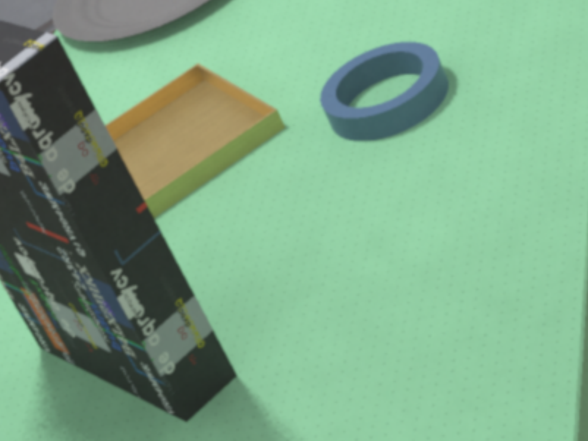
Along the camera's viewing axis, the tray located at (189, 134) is 1.7 m out.
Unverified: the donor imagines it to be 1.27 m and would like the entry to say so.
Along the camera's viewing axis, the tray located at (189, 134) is 1.7 m out.
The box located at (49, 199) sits 1.29 m from the camera.
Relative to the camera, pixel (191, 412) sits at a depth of 1.38 m.
